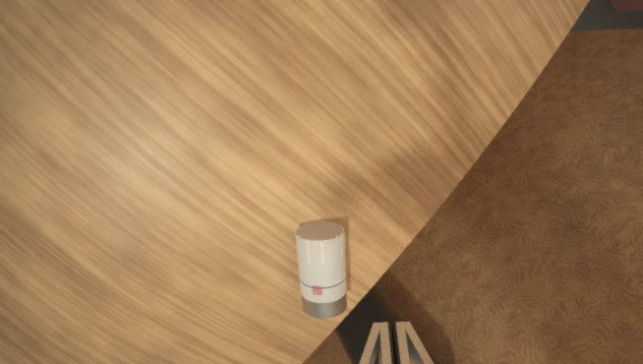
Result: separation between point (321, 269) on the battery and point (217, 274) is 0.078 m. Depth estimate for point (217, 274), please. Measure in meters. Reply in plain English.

0.241 m from the camera.

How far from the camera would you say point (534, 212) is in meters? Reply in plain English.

0.404 m from the camera.

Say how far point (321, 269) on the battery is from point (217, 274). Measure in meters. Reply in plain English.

Straight line: 0.078 m.

